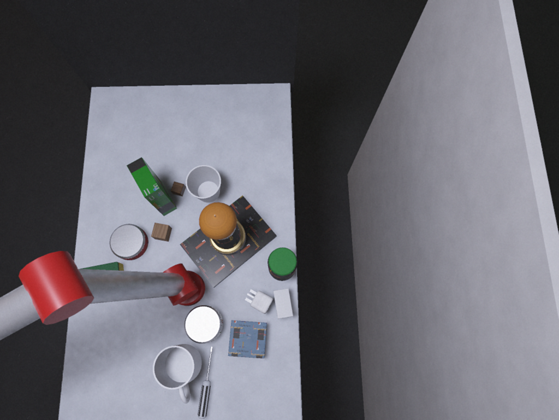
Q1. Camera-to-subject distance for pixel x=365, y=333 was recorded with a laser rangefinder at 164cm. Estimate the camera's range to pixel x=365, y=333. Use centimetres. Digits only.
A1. 164

